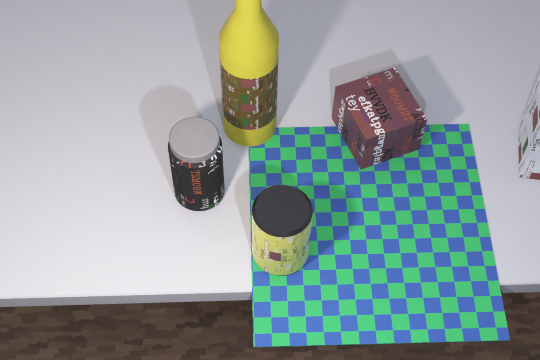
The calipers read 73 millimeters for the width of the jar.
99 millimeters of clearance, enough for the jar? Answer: yes
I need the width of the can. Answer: 79 millimeters
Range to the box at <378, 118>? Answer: Depth: 1317 millimeters.
